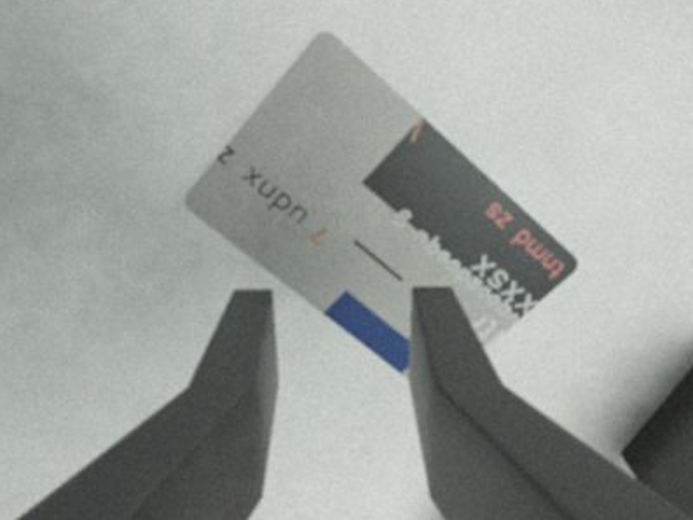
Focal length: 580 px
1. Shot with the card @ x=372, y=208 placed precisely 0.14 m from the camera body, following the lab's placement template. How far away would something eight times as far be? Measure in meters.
1.12 m.
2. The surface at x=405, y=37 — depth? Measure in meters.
Roughly 0.125 m.
